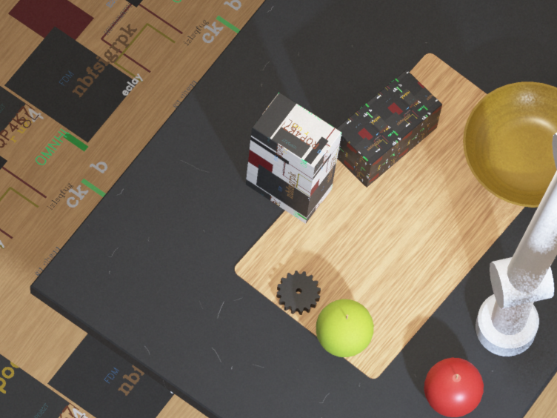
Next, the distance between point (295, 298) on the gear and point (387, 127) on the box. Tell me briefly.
Around 0.24 m.
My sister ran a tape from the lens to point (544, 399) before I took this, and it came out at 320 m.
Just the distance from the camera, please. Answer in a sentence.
It looks closer to 4.54 m, so I'd double-check that 320 m.
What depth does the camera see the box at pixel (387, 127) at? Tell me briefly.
Looks like 3.92 m.
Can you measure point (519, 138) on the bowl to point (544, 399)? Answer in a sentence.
They're about 0.65 m apart.
